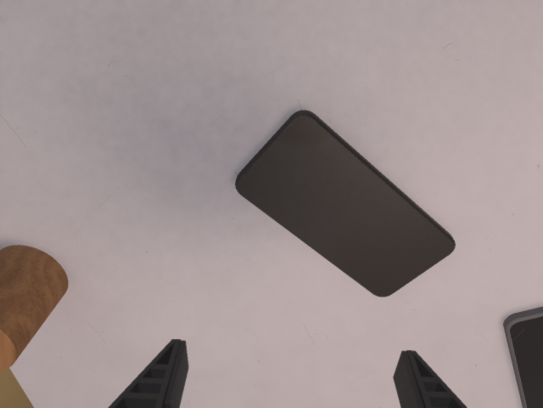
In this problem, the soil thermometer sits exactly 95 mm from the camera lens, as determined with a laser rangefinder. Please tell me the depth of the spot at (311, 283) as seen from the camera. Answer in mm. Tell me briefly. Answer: The depth is 299 mm.
